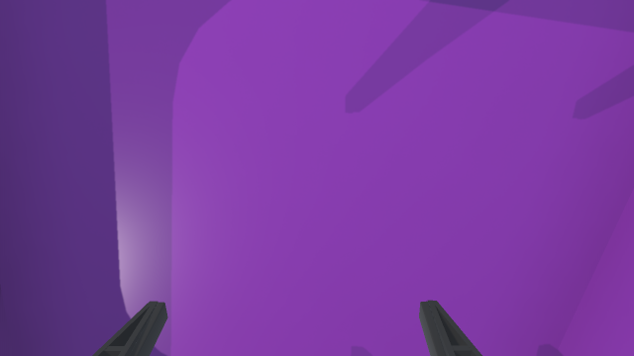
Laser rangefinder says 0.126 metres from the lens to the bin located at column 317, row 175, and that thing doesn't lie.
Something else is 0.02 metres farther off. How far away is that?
Going by the figure you gave, it's 0.146 metres.
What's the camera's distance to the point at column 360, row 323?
The camera is 0.146 metres from the point at column 360, row 323.
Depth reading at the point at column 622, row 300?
0.121 metres.
